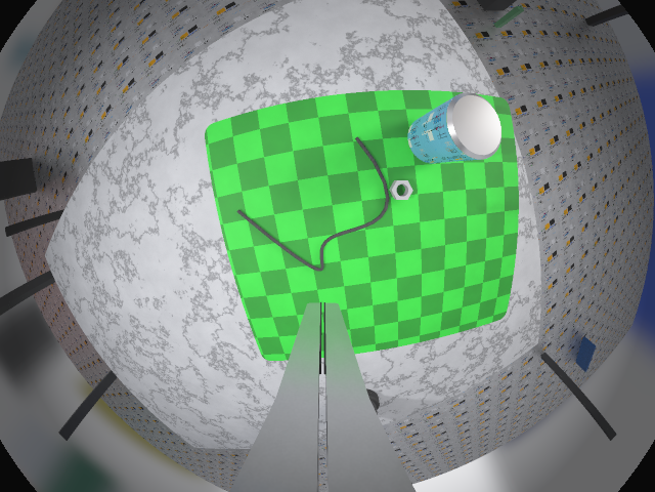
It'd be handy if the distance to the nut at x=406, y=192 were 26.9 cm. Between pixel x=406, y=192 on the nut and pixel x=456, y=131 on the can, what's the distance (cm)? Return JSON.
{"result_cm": 13}
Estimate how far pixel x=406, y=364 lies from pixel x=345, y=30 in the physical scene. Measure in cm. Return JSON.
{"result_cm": 56.5}
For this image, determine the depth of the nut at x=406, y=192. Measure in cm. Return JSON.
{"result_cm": 29.6}
